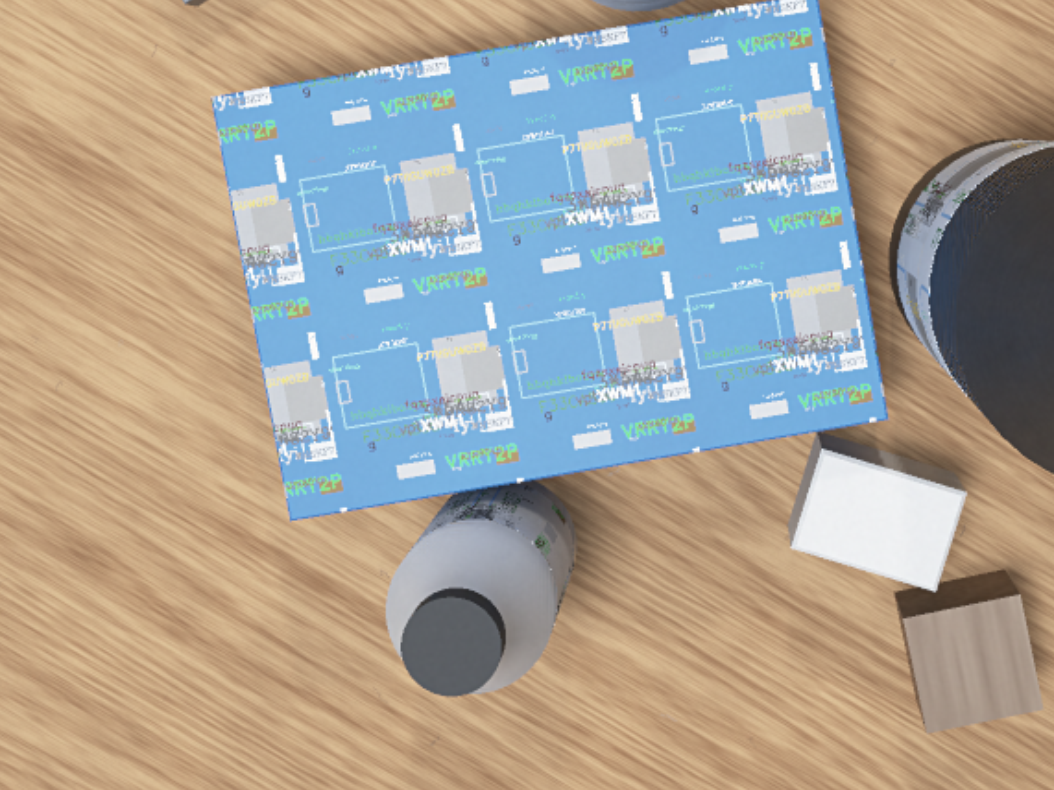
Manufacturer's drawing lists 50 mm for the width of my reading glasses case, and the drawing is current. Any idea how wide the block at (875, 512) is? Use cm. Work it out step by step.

Depth ≈ 73.5 cm
Endpoints: (800, 488), (952, 534)
Size in pixels = √((952 - 800)² + (534 - 488)²) = 159 px
Focal length ≈ 2120 px
Physical size = depth × size in pixels / focal length = 73.5 × 159 / 2120 = 5.5 cm
